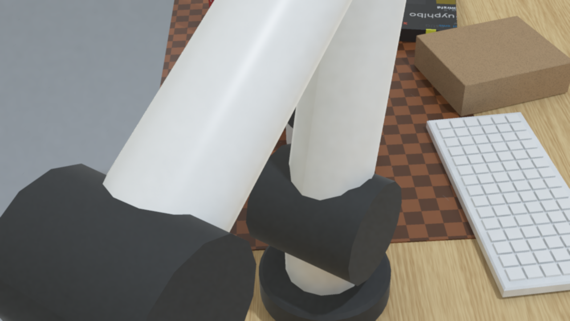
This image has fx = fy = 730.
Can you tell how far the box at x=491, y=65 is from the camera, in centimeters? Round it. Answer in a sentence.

The box at x=491, y=65 sits 102 centimeters from the camera.

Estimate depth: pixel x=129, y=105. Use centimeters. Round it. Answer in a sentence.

Pixel x=129, y=105 has a depth from the camera of 234 centimeters.

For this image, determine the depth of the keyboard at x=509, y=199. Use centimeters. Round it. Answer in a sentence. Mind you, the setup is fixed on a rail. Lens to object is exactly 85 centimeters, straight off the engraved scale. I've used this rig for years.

The distance from the camera to the keyboard at x=509, y=199 is 85 centimeters.

